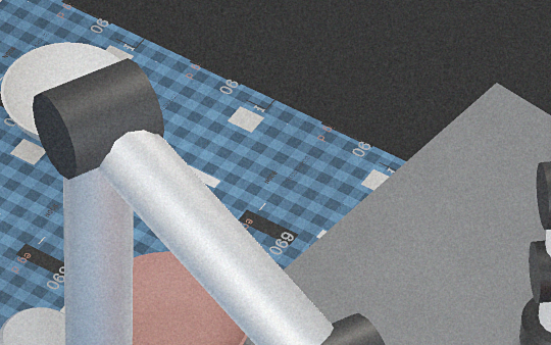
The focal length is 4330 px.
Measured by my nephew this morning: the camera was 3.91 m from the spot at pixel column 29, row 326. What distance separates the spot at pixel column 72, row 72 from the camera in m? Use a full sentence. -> The z-distance from the camera to the spot at pixel column 72, row 72 is 4.26 m.
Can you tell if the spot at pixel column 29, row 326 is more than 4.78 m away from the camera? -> No
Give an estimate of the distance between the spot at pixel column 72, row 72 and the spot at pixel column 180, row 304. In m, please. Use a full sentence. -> A string stretched from the spot at pixel column 72, row 72 to the spot at pixel column 180, row 304 would measure 0.31 m.
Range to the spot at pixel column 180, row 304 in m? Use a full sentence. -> Along the camera's viewing axis, the spot at pixel column 180, row 304 is 4.07 m out.
